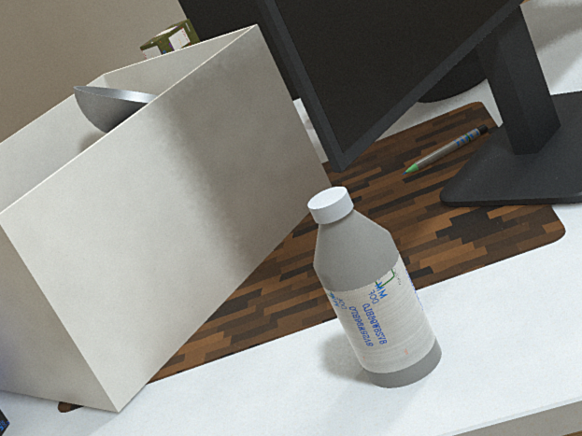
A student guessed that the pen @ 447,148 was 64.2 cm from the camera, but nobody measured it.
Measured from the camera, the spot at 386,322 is 61 cm away.
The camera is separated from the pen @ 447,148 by 96 cm.
